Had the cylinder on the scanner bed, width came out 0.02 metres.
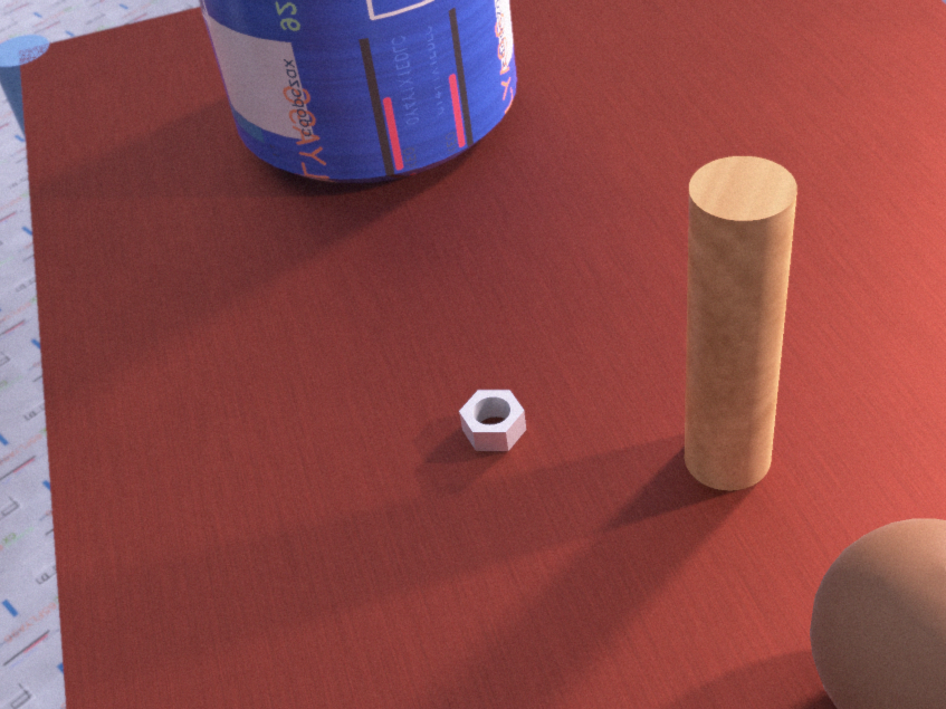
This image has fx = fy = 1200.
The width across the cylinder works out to 0.02 metres.
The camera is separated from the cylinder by 0.25 metres.
